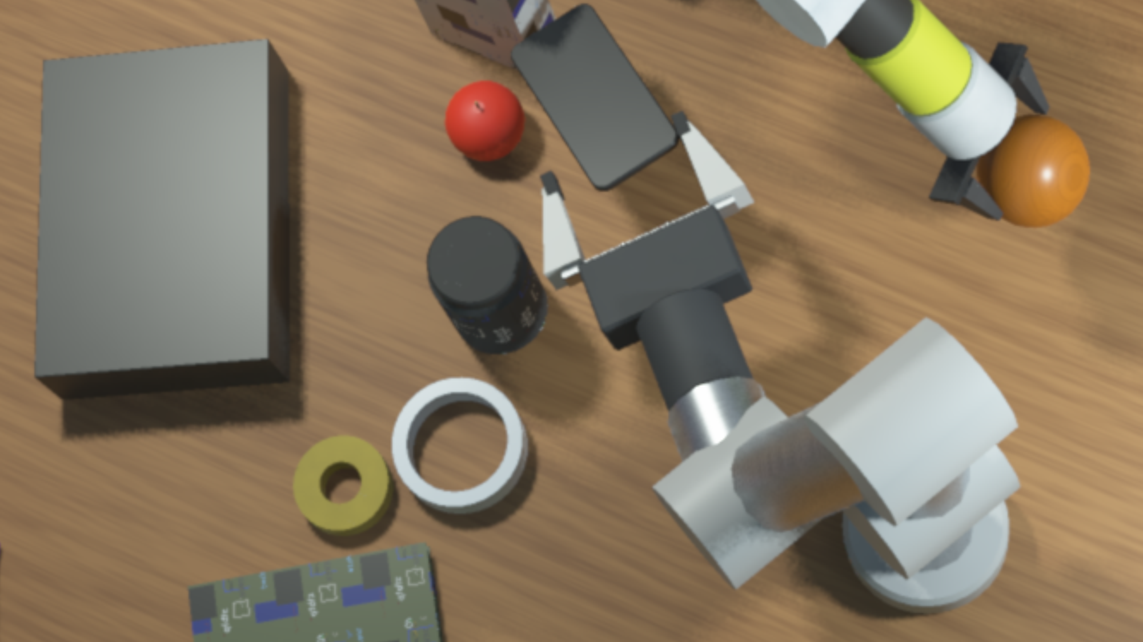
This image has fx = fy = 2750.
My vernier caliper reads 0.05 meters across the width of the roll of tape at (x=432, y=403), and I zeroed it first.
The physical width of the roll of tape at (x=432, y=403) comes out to 0.05 meters.
